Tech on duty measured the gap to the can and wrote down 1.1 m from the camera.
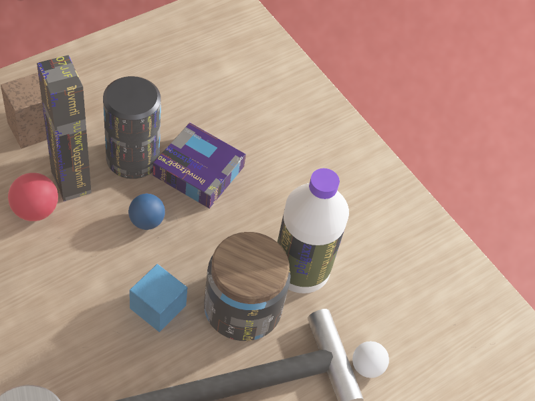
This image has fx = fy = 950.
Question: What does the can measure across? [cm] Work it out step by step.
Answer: Distance from the camera ≈ 110.0 cm (given)
Endpoints: (104, 127), (160, 127)
Apparent span = 160 - 104 = 56 px
Physical span = distance from the camera × apparent span / focal length = 110.0 × 56 / 950 = 6.5 cm
